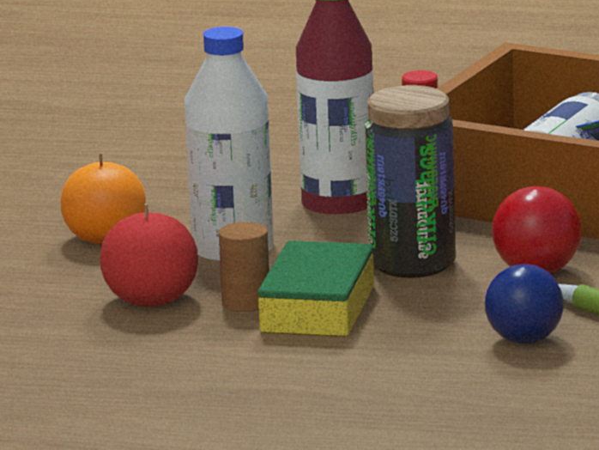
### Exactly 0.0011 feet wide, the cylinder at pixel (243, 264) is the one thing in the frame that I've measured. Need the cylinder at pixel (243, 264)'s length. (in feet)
Around 0.2 feet

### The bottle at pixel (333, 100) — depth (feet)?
Around 9.7 feet

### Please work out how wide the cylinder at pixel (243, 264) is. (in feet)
0.0011 feet can't be right. It looks like about 0.1 feet.

